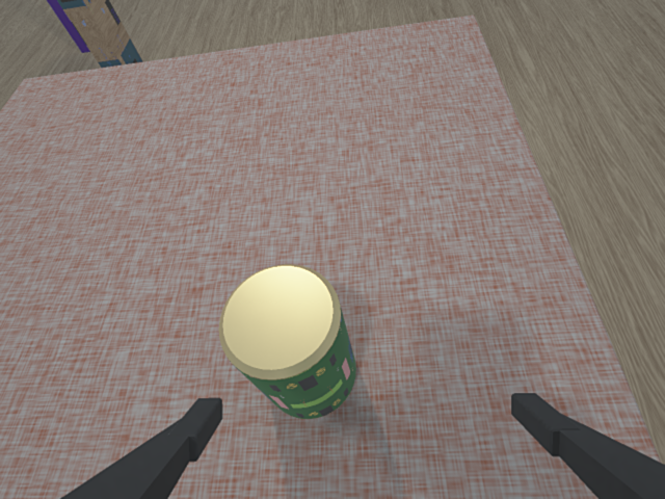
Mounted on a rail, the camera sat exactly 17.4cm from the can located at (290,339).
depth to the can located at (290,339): 17.4cm
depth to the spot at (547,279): 26.5cm
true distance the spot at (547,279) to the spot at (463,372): 8.8cm
